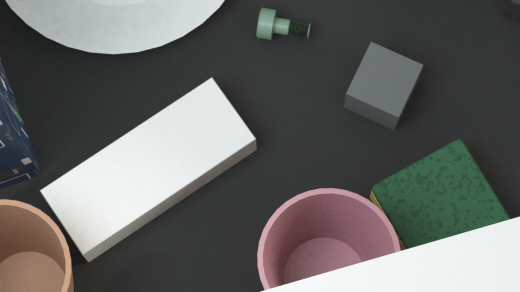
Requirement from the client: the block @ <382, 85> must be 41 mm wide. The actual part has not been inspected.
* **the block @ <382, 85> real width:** 35 mm
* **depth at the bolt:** 822 mm
